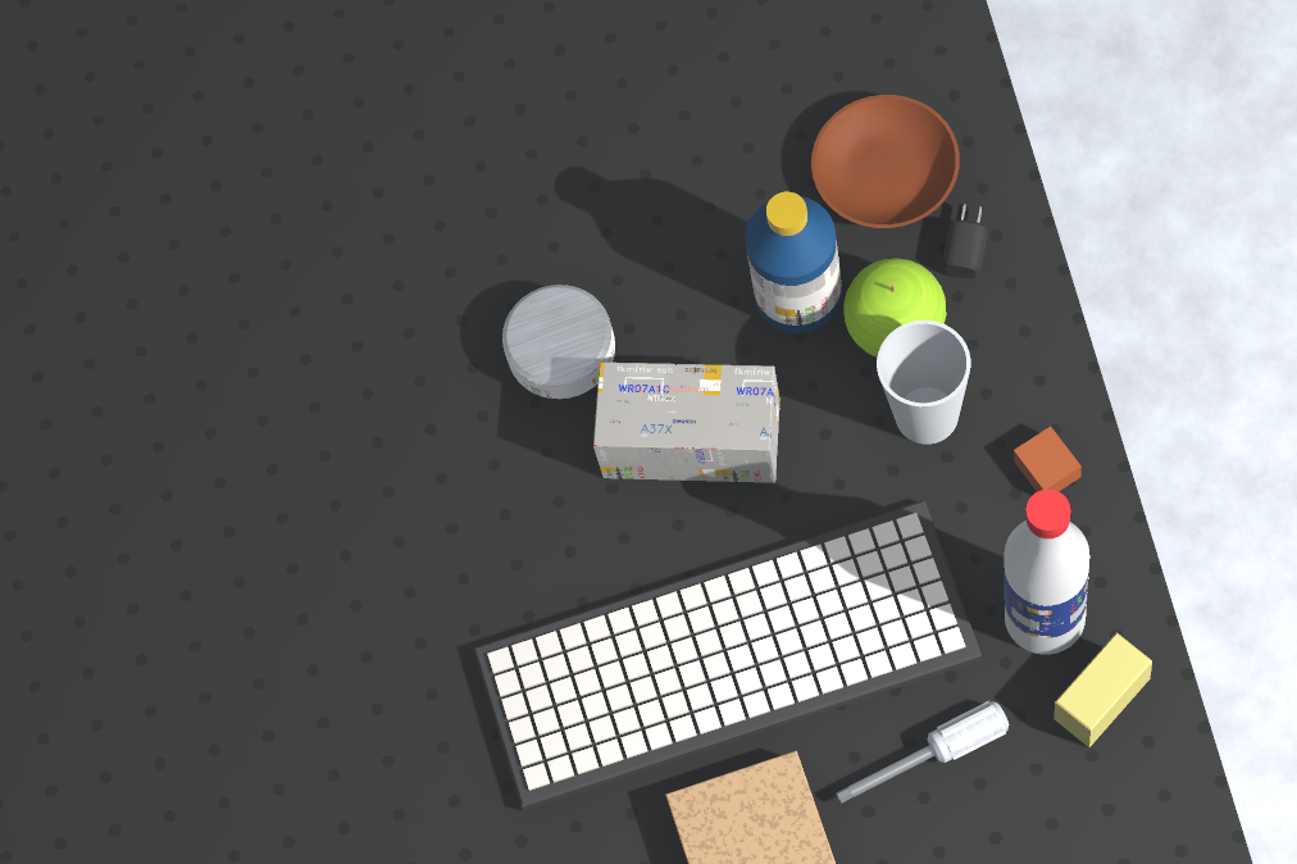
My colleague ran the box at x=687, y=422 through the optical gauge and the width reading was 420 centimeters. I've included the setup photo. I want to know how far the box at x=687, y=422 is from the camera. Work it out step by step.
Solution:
420 centimeters can't be right, so I'll go by the picture.
True span: about 9.0 cm
Opposite edges: (685, 480), (688, 365)
Span in the image = sqrt((688 - 685)^2 + (480 - 365)^2) = 115 px
Focal length: about 3330 px
Distance = focal length * true span / span in the image = 3330 * 9.0 / 115 = 260.6 cm
